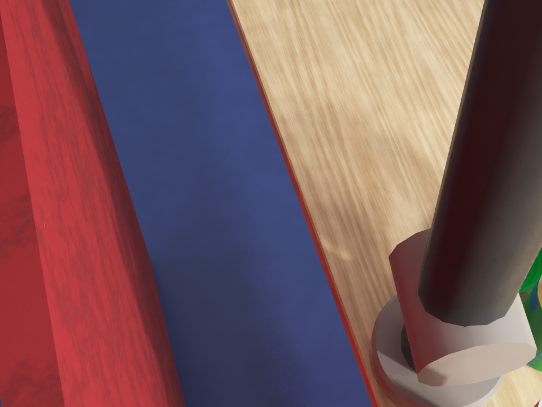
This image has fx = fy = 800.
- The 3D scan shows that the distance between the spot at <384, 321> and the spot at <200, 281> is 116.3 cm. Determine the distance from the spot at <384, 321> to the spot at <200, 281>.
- 116.3 cm, as you mentioned.
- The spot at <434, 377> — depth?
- That's 86.4 cm.
